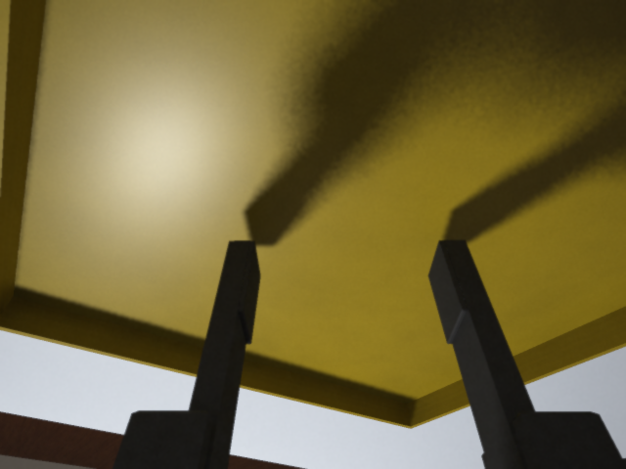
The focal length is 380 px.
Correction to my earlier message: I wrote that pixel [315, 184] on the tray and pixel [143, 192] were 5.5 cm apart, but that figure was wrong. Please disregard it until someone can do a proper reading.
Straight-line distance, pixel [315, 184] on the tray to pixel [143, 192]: 5.9 cm.
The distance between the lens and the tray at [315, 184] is 12.5 cm.
